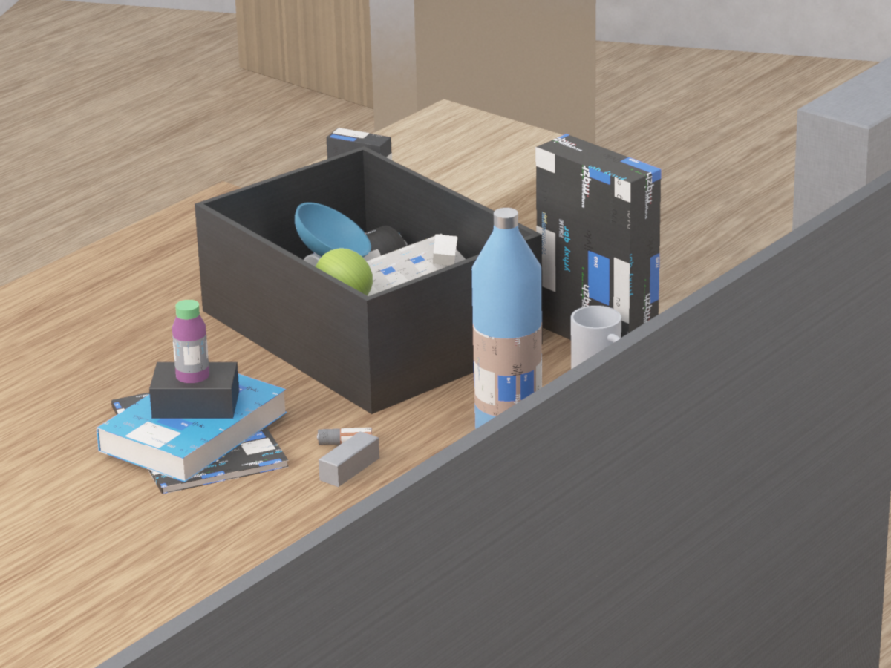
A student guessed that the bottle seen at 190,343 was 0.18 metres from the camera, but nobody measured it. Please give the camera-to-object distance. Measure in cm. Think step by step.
Physical size: about 4.3 cm
Edge pixels: (173, 342), (206, 340)
Apparent size = sqrt((206 - 173)^2 + (342 - 340)^2) = 33 px
Focal length: about 2590 px
Depth = focal length * physical size / apparent size = 2590 * 4.3 / 33 = 337.5 cm
